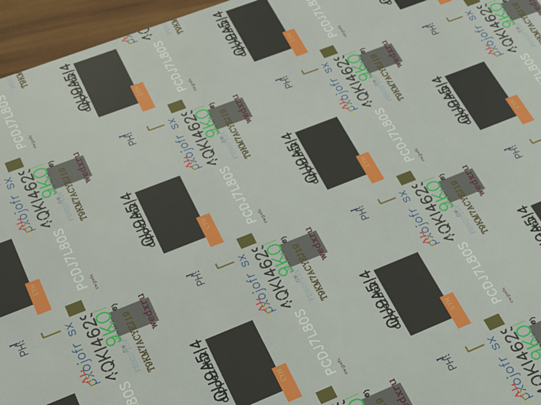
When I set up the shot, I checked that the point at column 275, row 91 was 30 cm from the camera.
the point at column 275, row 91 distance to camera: 30 cm
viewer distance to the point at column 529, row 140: 29.4 cm
